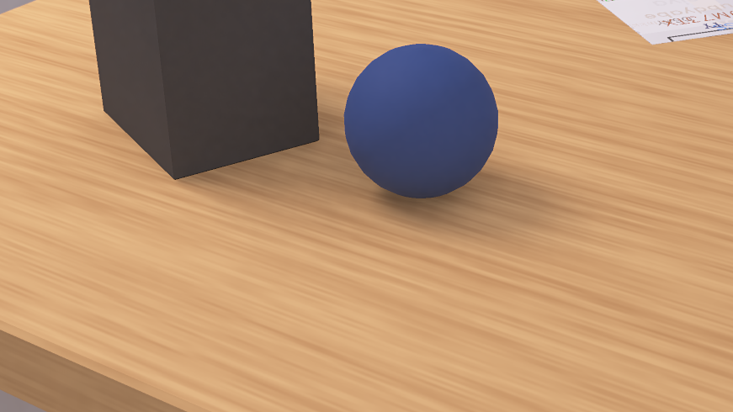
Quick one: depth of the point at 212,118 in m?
about 0.549 m

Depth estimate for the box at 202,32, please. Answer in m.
about 0.532 m

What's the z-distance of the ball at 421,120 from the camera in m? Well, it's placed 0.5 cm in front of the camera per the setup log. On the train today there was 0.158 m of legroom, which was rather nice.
About 0.496 m, going by the photo. Is 0.5 cm a typo?

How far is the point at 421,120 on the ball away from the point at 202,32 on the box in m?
about 0.095 m

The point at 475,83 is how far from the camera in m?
about 0.507 m

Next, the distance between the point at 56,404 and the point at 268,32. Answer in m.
about 0.167 m

